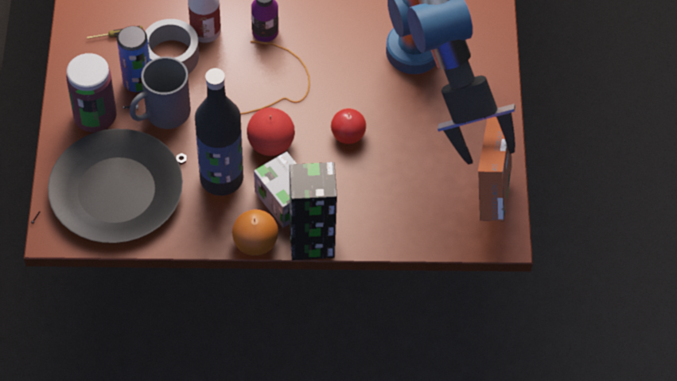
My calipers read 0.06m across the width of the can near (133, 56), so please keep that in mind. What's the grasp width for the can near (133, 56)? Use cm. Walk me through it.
Real size ~ 6.0 cm (as stated)
So the width is 6.0 cm.
